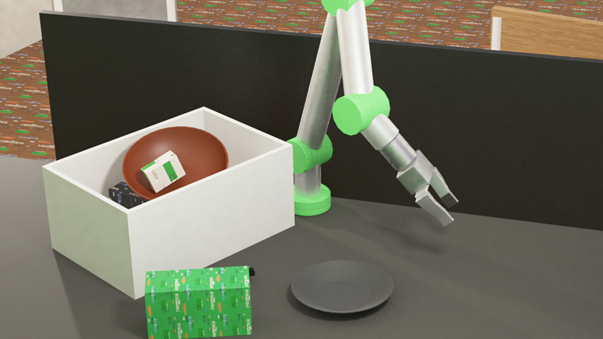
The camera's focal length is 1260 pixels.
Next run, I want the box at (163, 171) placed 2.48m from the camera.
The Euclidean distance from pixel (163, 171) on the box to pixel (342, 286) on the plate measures 0.39m.
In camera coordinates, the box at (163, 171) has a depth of 2.31m.
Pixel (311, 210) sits 2.45m from the camera.
